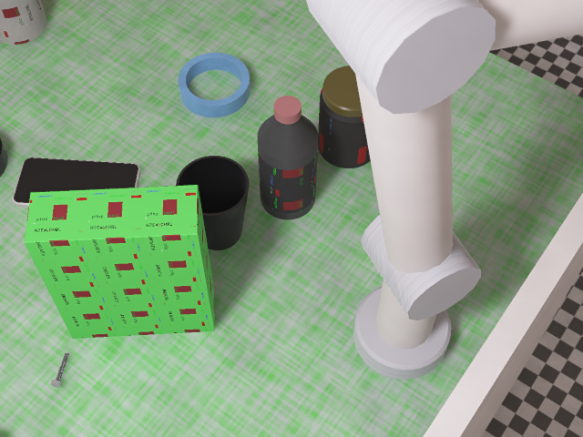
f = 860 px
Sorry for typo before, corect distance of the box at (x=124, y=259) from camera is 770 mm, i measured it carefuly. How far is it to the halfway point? 385 mm
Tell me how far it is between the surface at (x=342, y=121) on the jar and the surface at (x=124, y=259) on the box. 305 mm
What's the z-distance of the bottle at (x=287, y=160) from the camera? 886 mm
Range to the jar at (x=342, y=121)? 943 mm
